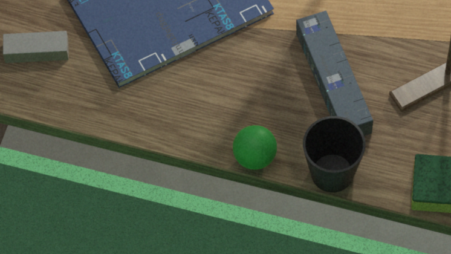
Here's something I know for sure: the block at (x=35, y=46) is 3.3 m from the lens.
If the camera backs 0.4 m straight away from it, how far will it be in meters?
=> 3.7
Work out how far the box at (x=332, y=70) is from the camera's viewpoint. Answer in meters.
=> 3.3
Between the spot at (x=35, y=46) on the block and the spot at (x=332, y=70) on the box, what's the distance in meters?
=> 0.52
